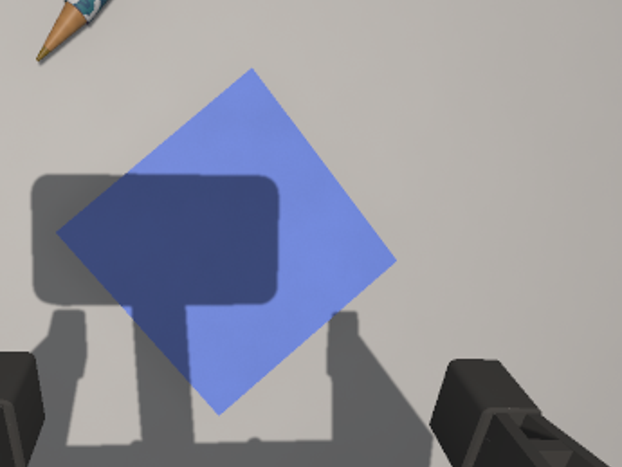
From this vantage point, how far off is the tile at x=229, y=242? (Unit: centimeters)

18.6cm

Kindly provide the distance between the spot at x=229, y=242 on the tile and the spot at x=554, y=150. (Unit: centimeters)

14.1cm

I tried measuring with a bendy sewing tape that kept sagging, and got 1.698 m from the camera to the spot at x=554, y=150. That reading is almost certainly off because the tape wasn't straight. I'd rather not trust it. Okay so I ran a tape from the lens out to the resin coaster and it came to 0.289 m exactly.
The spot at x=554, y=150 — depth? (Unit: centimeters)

23.9cm

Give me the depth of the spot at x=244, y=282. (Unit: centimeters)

18.8cm

